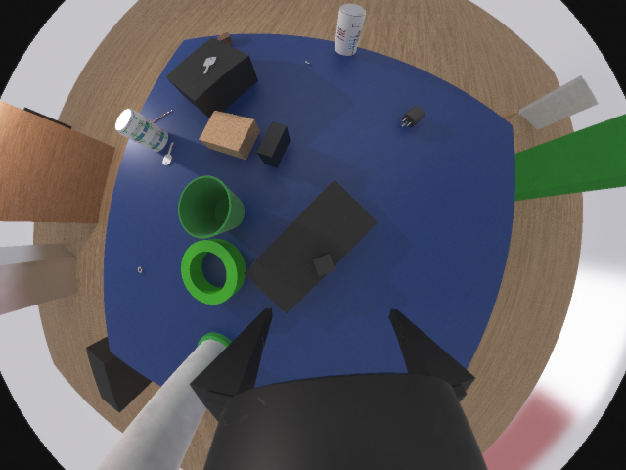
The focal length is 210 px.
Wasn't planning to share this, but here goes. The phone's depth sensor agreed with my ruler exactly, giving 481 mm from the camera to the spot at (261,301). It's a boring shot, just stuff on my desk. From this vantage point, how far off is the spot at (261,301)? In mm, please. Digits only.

481

